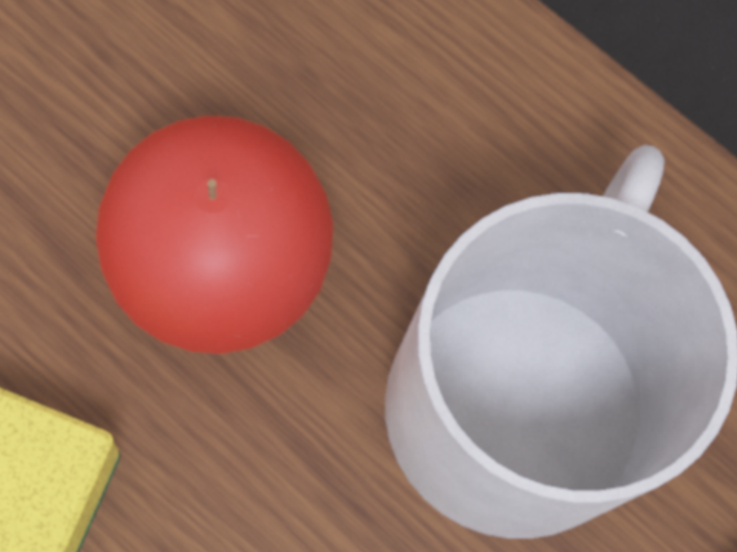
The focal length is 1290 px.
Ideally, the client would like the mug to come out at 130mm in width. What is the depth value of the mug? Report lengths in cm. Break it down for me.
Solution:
Physical size ≈ 11.6 cm
Opposite edges: (389, 434), (718, 286)
Size in pixels = √((718 − 389)² + (434 − 286)²) = 361 px
Depth = focal length × physical size ÷ size in pixels = 1290 × 11.6 ÷ 361 = 41.5 cm
